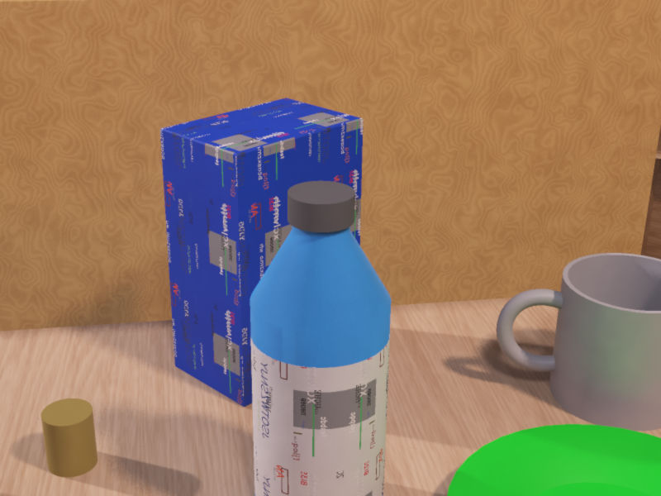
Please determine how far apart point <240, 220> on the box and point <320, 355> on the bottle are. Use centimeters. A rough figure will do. 14
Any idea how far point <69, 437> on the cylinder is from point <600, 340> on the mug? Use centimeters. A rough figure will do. 30
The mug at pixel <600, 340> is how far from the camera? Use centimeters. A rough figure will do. 54
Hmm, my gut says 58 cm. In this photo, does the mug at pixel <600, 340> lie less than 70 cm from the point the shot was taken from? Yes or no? Yes.
